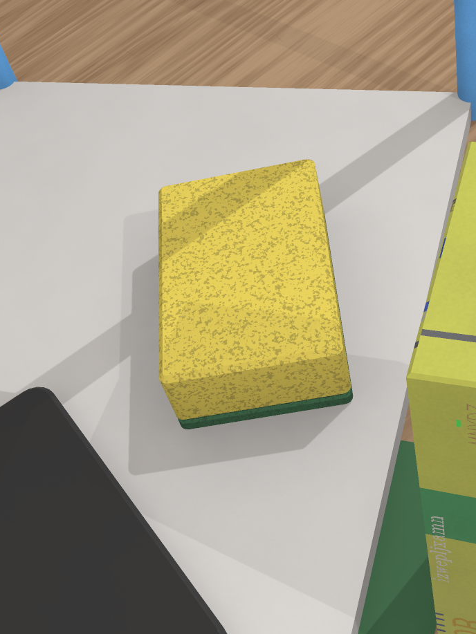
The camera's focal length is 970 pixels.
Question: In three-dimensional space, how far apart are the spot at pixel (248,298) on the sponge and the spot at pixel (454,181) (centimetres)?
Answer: about 12 centimetres

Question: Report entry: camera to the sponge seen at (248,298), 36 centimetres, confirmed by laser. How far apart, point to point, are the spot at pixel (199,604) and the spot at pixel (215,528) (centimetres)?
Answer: about 3 centimetres

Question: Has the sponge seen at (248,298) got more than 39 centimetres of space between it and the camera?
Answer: no

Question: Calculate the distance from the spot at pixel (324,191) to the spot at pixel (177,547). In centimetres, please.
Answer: about 18 centimetres

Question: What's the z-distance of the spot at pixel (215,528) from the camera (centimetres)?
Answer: about 34 centimetres

